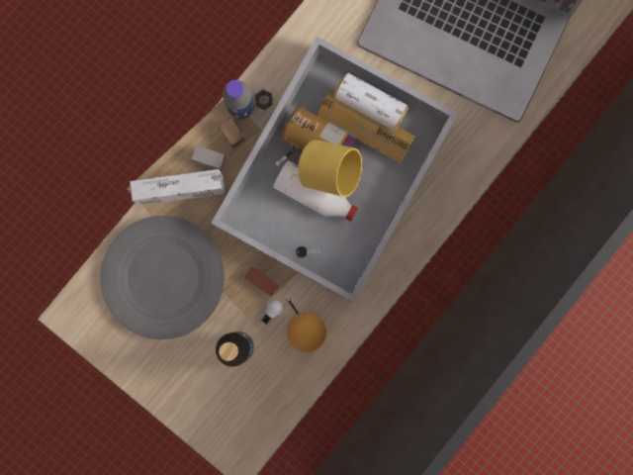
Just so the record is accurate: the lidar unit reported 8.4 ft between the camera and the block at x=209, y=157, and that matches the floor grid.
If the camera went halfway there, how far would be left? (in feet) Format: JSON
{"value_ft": 4.2}

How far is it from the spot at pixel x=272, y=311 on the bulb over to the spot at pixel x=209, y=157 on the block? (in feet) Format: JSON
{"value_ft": 1.4}

